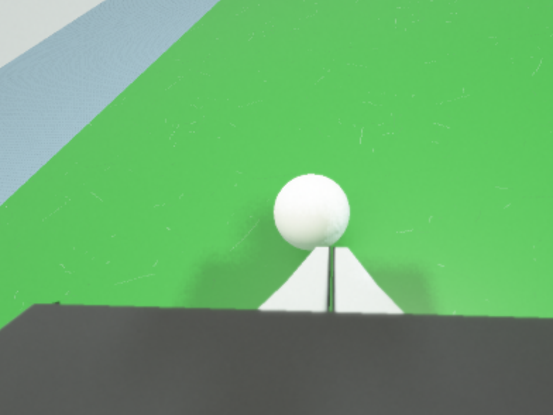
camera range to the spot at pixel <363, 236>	18.6 cm
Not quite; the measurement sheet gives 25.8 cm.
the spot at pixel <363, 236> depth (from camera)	25.8 cm
